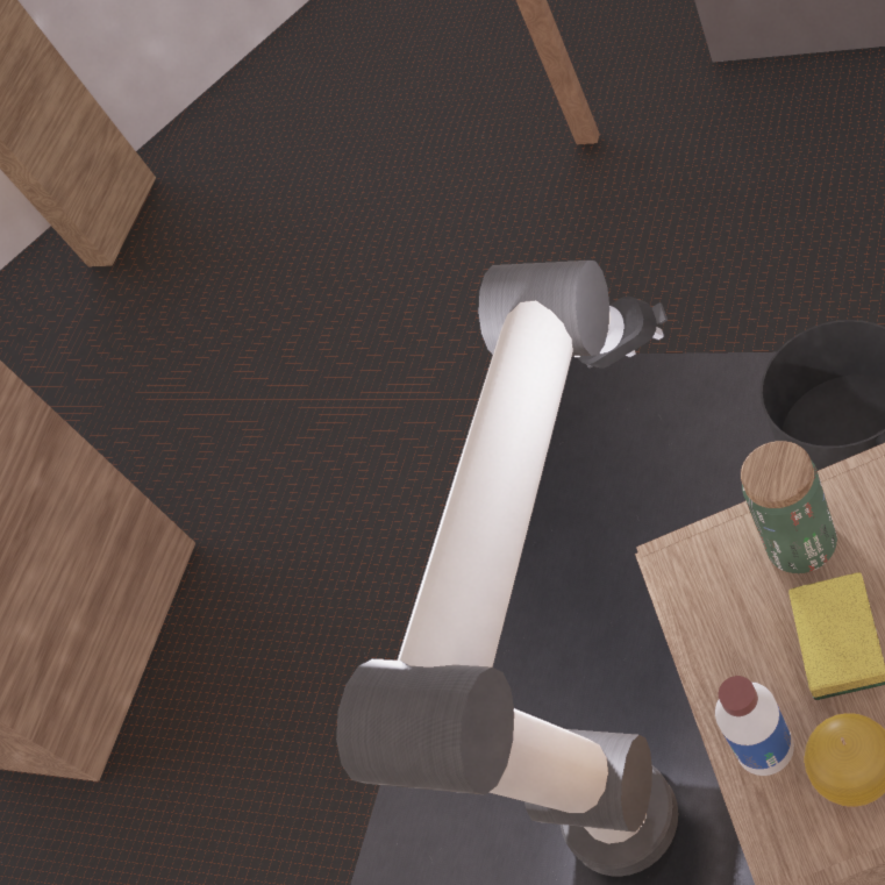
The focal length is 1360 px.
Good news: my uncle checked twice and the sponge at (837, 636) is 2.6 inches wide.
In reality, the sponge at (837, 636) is 2.6 inches wide.
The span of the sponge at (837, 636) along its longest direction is 4.2 inches.
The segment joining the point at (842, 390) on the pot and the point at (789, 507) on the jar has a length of 27.9 inches.
